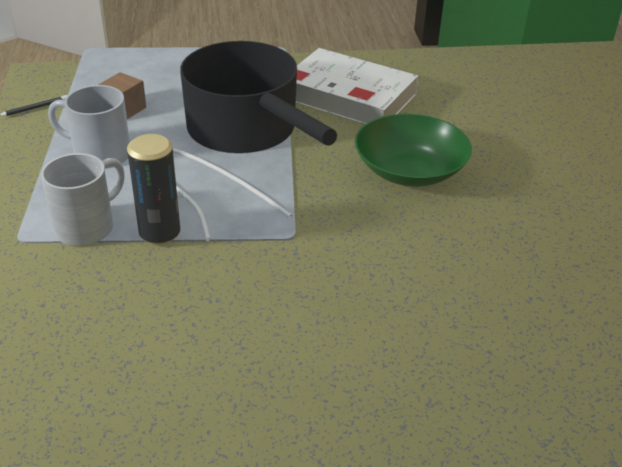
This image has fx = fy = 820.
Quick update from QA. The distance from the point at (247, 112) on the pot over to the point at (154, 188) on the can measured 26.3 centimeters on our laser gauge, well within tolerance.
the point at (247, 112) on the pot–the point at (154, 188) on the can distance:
26.3 centimeters
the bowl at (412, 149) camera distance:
136 centimeters
